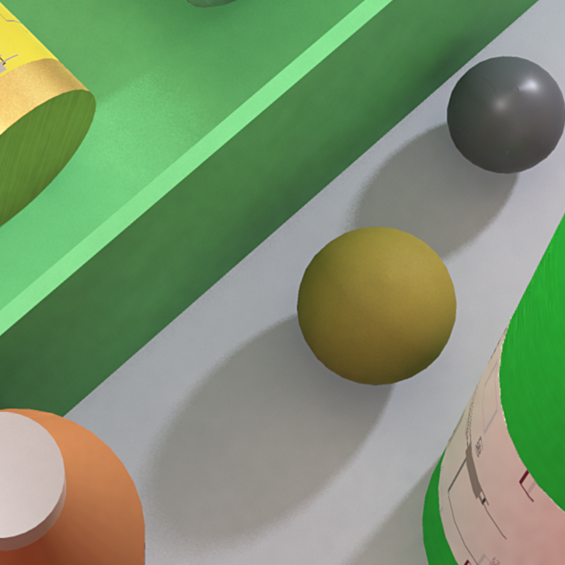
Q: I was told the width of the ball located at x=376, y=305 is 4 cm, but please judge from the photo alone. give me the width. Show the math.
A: Distance ≈ 67.0 cm
Endpoints: (302, 281), (451, 331)
Size in pixels = √((451 − 302)² + (331 − 281)²) = 157 px
Focal length ≈ 2100 px
Real size = distance × size in pixels ÷ focal length = 67.0 × 157 ÷ 2100 = 5.0 cm
